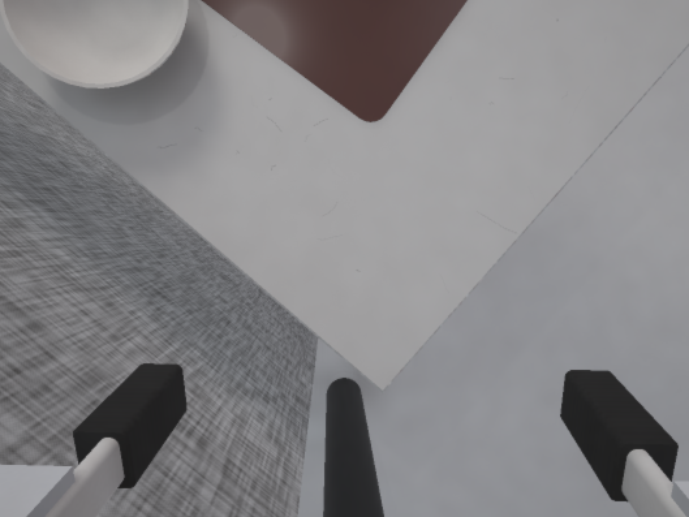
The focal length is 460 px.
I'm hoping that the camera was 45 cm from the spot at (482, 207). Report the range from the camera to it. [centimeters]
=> Somewhere near 37 cm.
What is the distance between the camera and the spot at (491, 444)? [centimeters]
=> The depth is 122 cm.
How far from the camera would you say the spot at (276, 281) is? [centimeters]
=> I'd say 37 cm.
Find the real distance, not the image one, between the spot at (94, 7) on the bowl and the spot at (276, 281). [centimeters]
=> It's about 24 cm.
